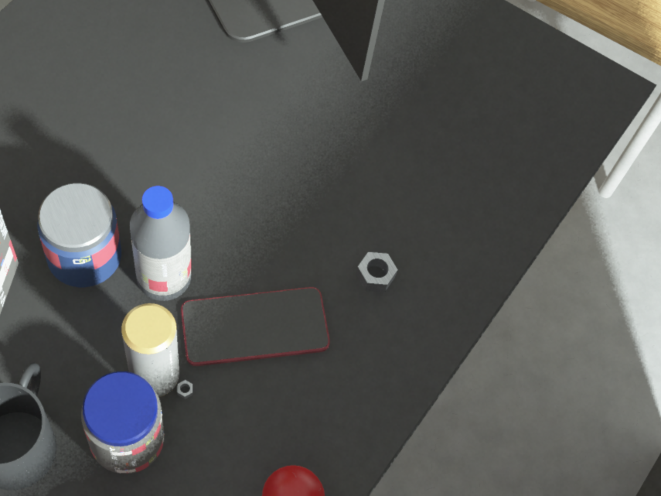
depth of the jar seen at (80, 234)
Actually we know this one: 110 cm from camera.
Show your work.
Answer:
Depth: about 110.0 cm (given)
No estimate is needed, so the answer is 110.0 cm.
